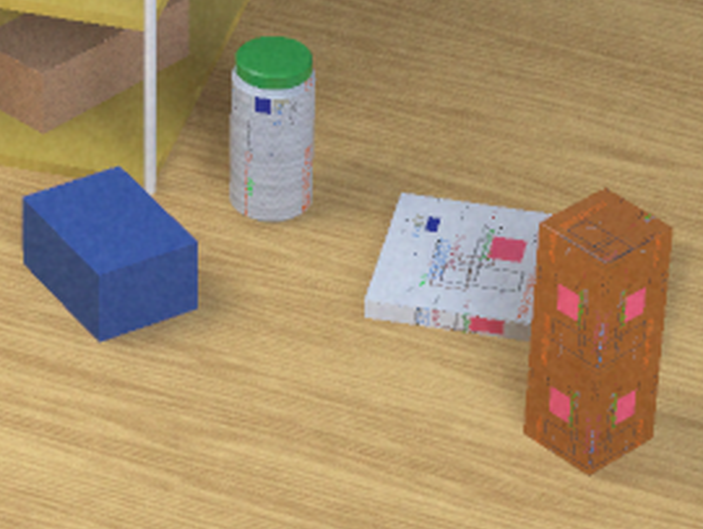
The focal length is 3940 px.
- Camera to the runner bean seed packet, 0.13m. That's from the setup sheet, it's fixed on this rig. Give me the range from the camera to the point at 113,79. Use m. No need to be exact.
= 3.4
